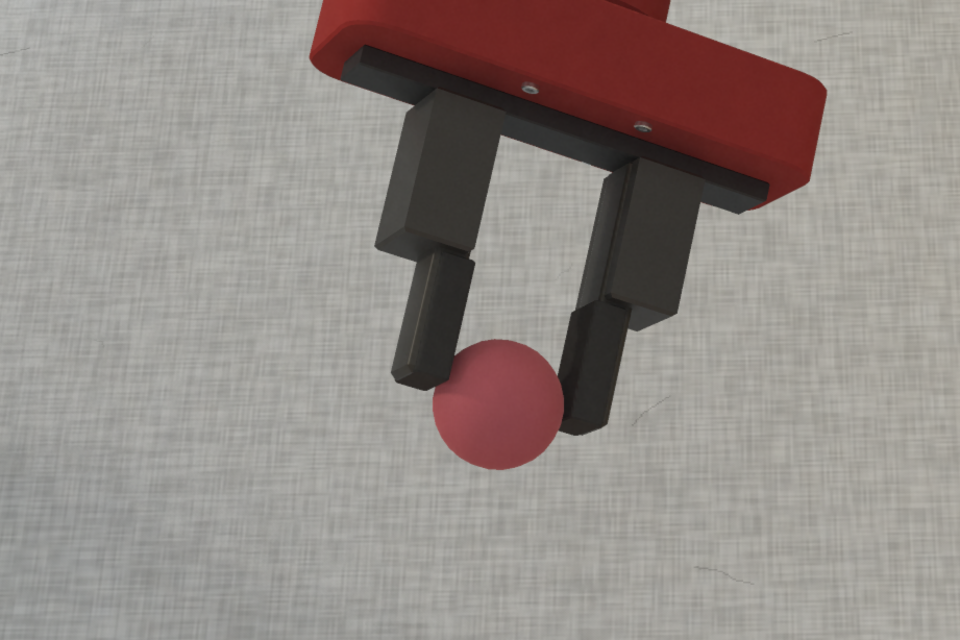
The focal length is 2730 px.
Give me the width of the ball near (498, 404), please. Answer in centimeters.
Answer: 3.3 centimetres
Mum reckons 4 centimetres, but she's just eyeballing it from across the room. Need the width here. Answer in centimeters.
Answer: 3.3 centimetres
